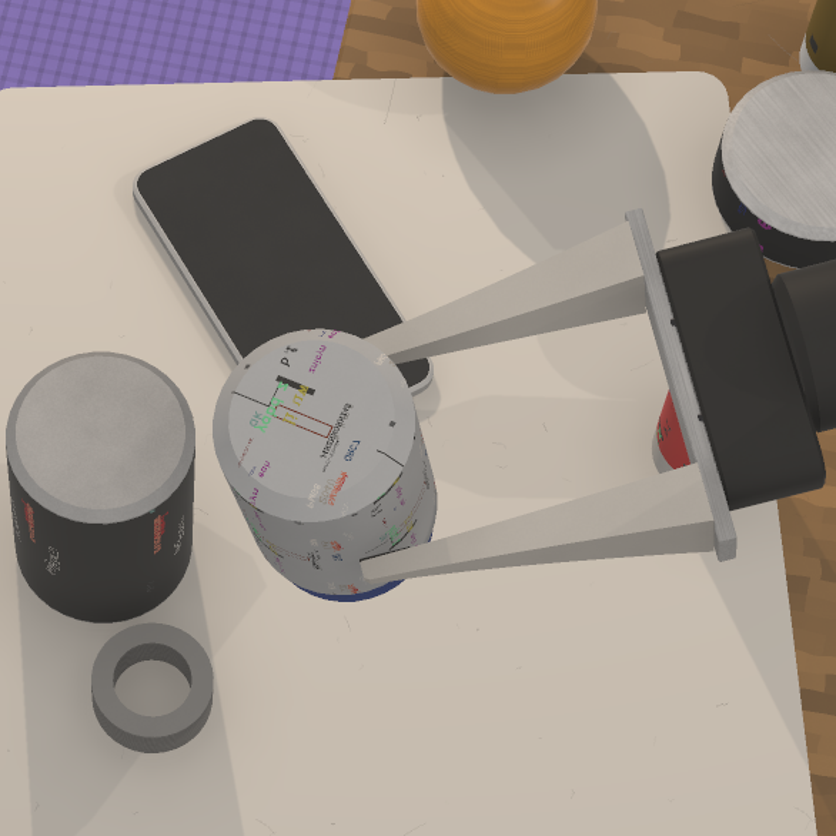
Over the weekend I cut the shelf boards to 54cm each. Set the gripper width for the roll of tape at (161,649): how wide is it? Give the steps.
Distance ~ 129.0 cm
Endpoints: (92, 688), (211, 688)
Apparent span = 211 - 92 = 119 px
Focal length ~ 3190 px
Actual span = distance * apparent span / focal length = 129.0 * 119 / 3190 = 4.8 cm
